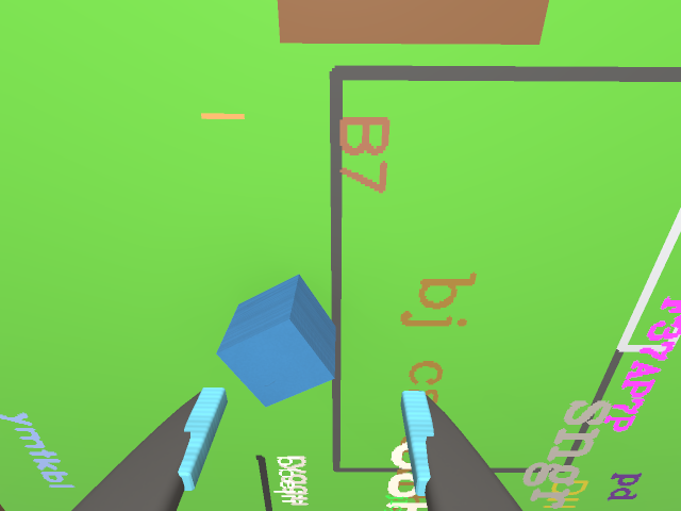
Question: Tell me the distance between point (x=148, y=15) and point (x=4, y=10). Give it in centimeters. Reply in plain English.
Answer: Estimated: 3.8 cm.

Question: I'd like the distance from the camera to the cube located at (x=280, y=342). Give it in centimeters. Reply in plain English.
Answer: About 10.7 cm from the camera.

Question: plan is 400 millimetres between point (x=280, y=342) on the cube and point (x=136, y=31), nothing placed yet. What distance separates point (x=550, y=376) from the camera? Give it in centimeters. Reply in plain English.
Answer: It's 15 cm away.

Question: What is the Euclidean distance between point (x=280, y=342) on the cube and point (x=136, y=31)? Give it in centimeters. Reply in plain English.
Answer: I'd say 9.5 cm.

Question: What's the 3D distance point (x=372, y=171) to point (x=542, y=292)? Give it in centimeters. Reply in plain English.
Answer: About 7.9 cm, straight-line.

